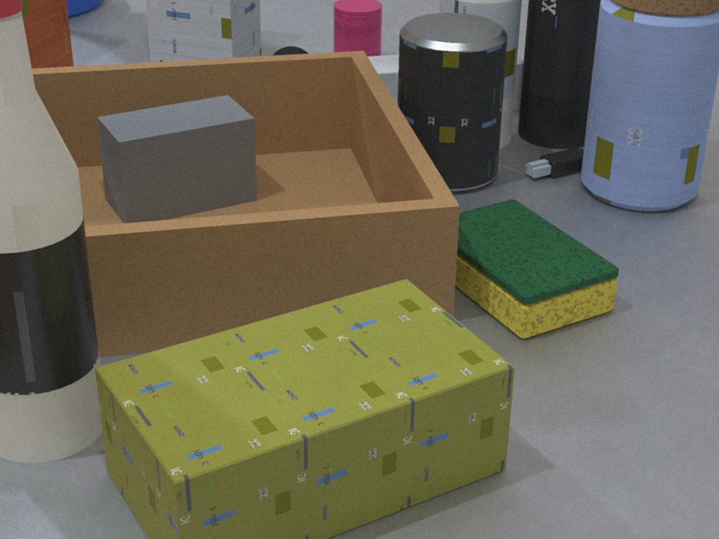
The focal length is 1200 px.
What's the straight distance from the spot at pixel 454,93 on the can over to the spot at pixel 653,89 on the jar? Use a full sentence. The distance from the spot at pixel 454,93 on the can to the spot at pixel 653,89 on the jar is 130 mm.
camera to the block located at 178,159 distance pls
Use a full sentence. The distance between the lens and the block located at 178,159 is 781 mm.
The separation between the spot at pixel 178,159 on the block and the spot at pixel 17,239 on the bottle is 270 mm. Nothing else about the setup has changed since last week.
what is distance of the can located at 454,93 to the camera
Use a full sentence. The camera is separated from the can located at 454,93 by 808 mm.
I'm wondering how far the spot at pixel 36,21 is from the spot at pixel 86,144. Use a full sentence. Taking depth into account, the spot at pixel 86,144 and the spot at pixel 36,21 are 183 mm apart.
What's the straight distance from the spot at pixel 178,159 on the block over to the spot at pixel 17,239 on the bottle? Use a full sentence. From the spot at pixel 178,159 on the block to the spot at pixel 17,239 on the bottle it is 270 mm.
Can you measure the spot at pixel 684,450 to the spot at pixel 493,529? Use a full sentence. The direct distance between the spot at pixel 684,450 and the spot at pixel 493,529 works out to 117 mm.
